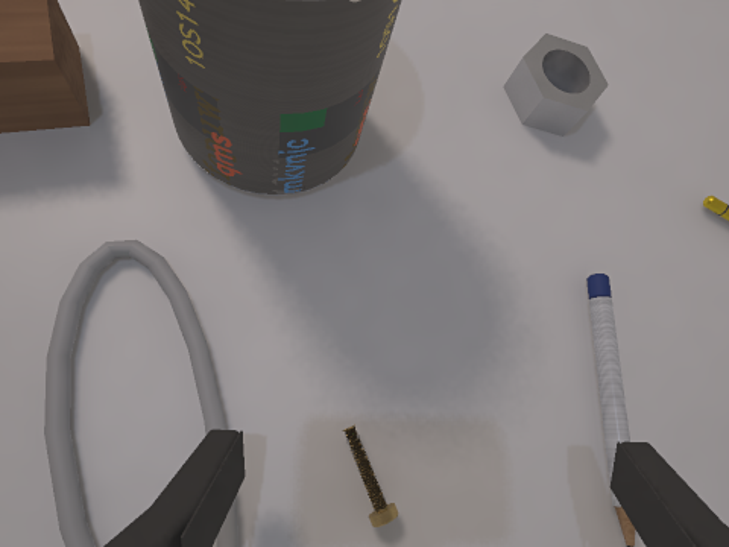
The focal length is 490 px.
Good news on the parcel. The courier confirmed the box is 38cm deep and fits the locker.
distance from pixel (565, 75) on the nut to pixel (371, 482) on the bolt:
20.7cm.
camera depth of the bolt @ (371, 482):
16.2cm.
